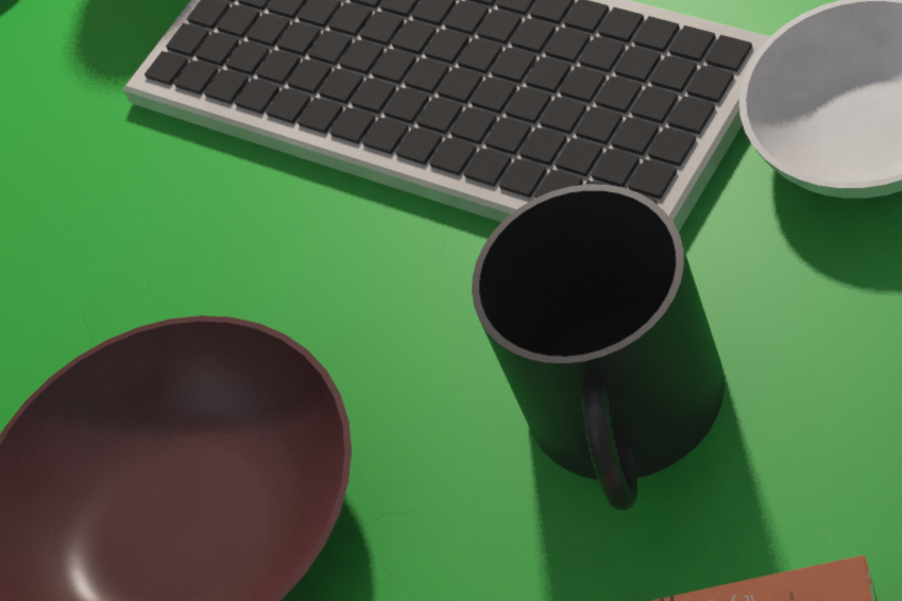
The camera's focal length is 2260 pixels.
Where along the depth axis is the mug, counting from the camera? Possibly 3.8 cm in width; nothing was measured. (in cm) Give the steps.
Actual size: about 8.2 cm
Edge pixels: (510, 387), (699, 299)
Size in pixels = sqrt((699 - 510)^2 + (387 - 299)^2) = 208 px
Depth = focal length * actual size / size in pixels = 2260 * 8.2 / 208 = 89.1 cm
